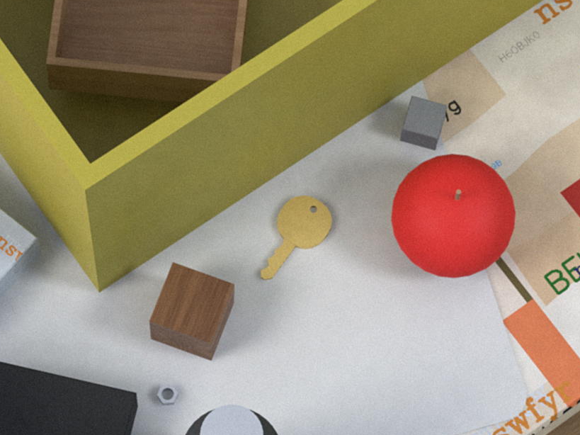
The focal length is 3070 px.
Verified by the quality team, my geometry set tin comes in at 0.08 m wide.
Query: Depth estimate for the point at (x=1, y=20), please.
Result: approximately 1.67 m
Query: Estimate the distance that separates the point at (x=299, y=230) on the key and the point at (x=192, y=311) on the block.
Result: approximately 0.08 m
